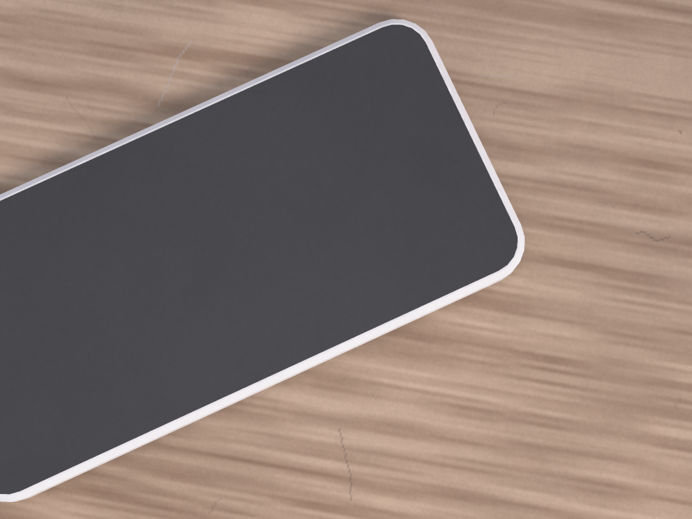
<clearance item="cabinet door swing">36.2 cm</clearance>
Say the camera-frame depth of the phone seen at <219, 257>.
38.8 cm
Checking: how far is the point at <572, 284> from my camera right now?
39.3 cm
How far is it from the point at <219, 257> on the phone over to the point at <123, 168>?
3.5 cm
